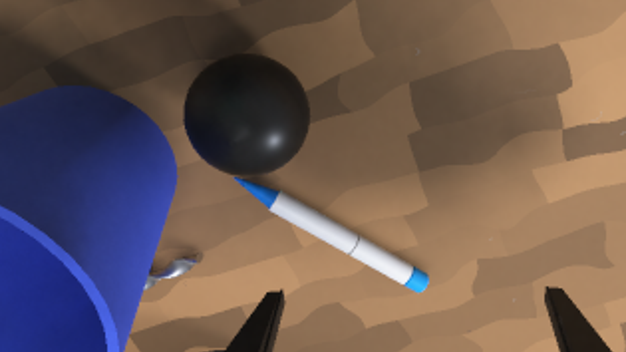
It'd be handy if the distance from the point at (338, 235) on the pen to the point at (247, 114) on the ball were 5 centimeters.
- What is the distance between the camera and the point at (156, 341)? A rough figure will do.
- 28 centimeters
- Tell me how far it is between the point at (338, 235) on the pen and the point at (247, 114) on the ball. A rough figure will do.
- 7 centimeters
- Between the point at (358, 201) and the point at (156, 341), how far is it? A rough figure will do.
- 12 centimeters
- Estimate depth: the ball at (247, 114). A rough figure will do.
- 18 centimeters
